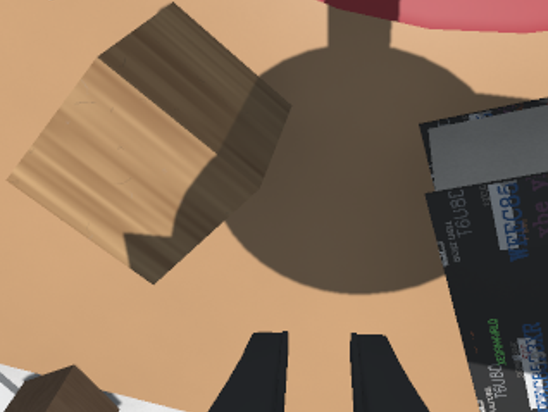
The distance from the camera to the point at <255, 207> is 16 centimeters.
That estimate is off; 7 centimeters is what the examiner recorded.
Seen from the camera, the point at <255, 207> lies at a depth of 7 centimeters.
